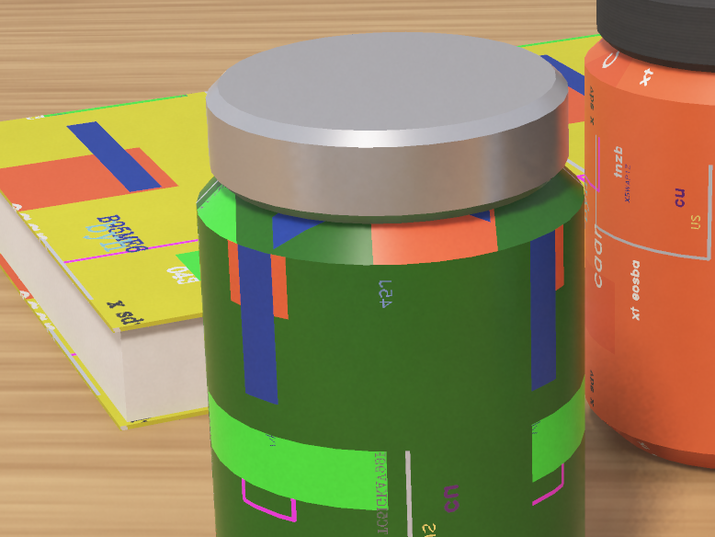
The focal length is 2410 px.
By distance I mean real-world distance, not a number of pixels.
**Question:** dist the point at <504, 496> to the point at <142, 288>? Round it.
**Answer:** about 6 inches

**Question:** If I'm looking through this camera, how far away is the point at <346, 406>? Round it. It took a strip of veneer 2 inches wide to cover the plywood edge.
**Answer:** about 15 inches

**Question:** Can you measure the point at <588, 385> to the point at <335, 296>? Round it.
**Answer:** about 5 inches

